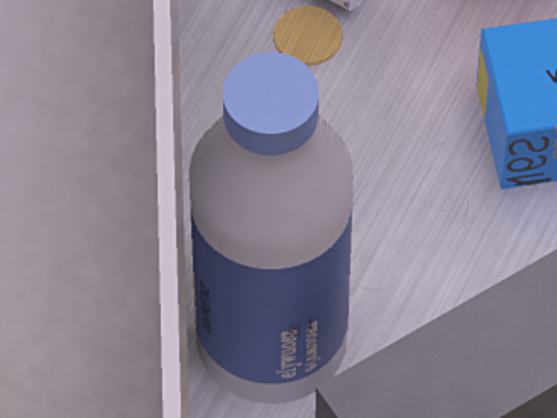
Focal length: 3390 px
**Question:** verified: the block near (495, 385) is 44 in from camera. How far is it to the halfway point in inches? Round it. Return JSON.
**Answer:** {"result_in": 22}

